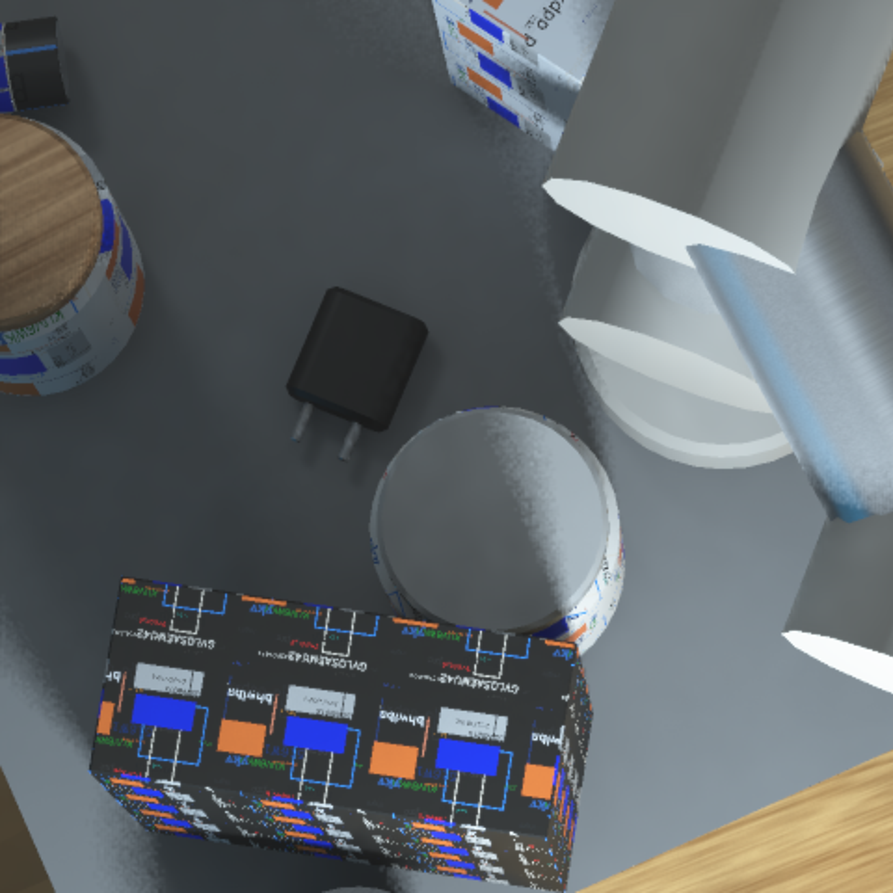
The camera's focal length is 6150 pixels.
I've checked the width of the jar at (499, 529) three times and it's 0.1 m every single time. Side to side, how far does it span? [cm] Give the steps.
Actual span ~ 10.0 cm, as given
No estimate is needed, so the answer is 10.0 cm.
